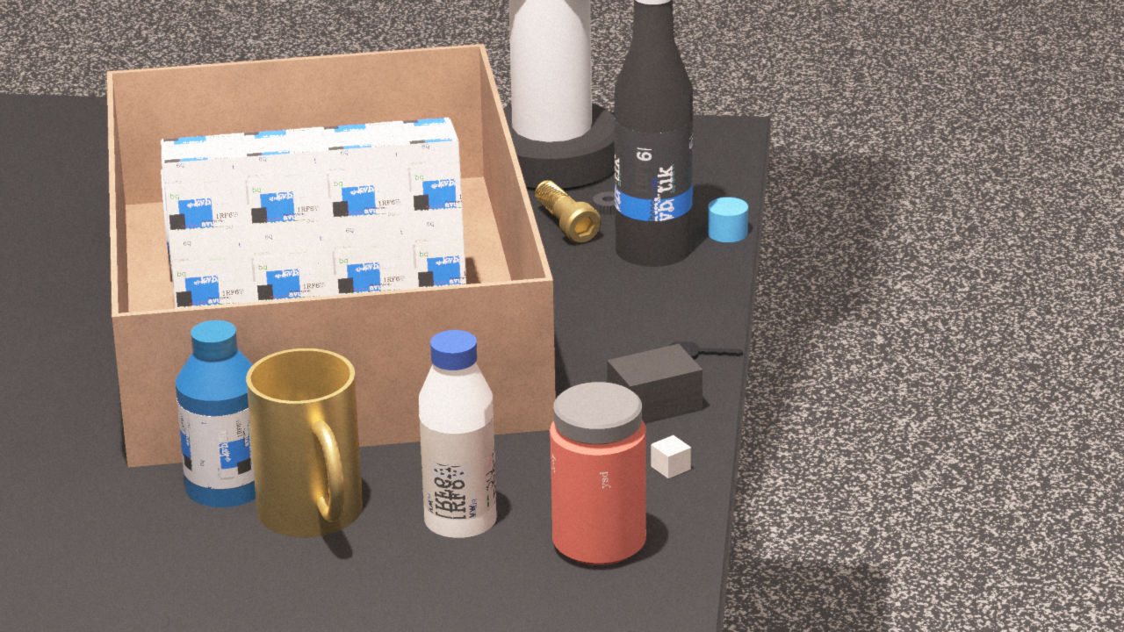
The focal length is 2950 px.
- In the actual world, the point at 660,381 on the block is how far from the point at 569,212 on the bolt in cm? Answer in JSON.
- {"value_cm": 28}
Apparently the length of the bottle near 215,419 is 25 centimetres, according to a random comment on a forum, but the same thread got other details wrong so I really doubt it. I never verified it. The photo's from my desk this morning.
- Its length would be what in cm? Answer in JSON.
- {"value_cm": 13}
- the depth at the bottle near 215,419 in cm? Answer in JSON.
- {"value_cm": 197}
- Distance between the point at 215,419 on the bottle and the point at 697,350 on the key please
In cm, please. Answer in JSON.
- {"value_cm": 39}
